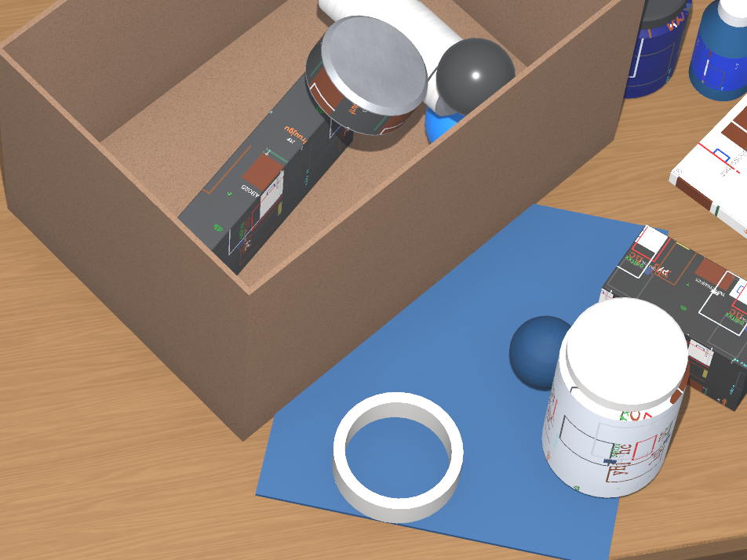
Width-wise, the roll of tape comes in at 0.09 metres.
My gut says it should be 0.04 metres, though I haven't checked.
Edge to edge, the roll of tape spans 0.09 metres.
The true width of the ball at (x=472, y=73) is 0.05 metres.
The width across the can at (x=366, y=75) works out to 0.08 metres.
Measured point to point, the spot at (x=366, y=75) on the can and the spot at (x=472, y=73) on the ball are 0.08 metres apart.
